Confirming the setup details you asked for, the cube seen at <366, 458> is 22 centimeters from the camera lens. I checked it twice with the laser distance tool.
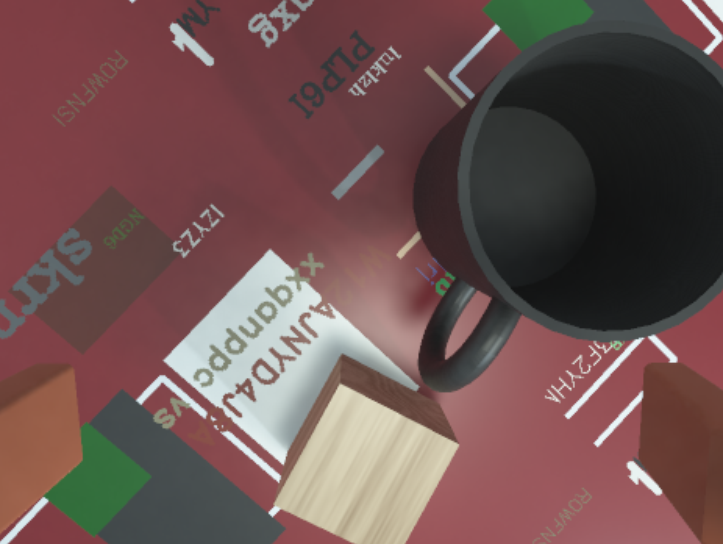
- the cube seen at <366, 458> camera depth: 22 centimeters
